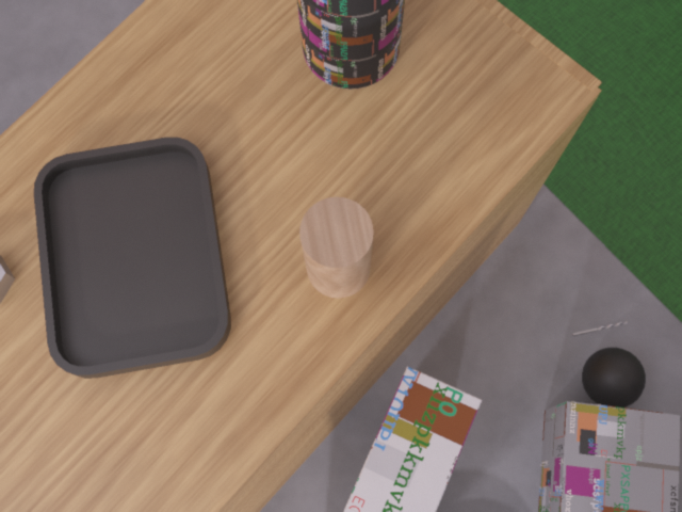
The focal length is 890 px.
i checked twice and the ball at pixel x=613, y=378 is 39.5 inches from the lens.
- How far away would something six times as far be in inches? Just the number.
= 237
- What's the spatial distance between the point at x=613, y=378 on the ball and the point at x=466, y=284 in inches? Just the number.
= 8.3
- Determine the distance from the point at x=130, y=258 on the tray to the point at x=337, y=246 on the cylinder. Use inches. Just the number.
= 7.6
